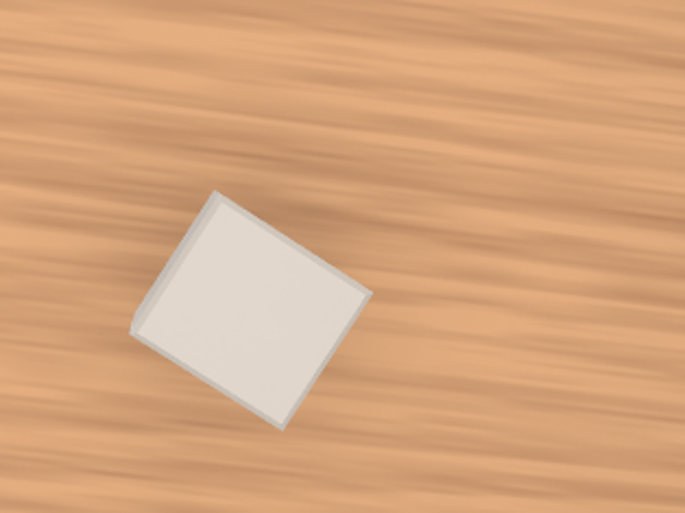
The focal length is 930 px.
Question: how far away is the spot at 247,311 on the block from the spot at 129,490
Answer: 5.5 cm

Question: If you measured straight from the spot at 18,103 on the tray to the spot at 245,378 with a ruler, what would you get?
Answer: 7.3 cm

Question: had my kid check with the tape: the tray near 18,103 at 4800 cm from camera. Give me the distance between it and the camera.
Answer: I think there's been a mix-up: it looks like 18.1 cm, not 4800 cm.

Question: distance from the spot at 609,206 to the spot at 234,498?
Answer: 10 cm

